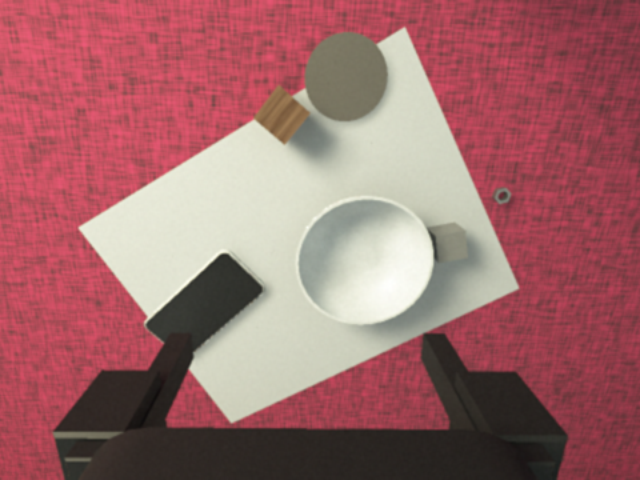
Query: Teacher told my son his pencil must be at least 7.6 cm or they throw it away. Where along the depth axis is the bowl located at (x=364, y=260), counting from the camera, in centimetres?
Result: Roughly 47.4 cm
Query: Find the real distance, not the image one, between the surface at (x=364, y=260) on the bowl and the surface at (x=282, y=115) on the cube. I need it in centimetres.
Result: Roughly 19.5 cm
